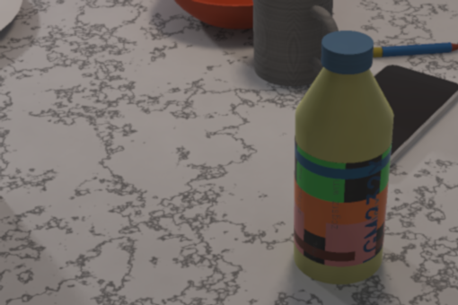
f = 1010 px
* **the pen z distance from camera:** 0.9m
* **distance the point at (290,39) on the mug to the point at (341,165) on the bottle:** 0.265m
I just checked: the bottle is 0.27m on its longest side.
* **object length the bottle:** 0.27m
